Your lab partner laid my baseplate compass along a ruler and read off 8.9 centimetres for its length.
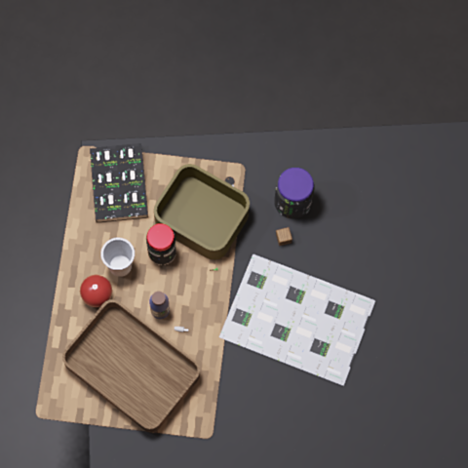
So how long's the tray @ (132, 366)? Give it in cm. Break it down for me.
Depth ≈ 296.8 cm
Endpoints: (83, 327), (179, 403)
Span in the image = sqrt((179 - 83)^2 + (403 - 327)^2) = 122 px
Focal length ≈ 1340 px
Real span = depth * span in the image / focal length = 296.8 * 122 / 1340 = 27.0 cm
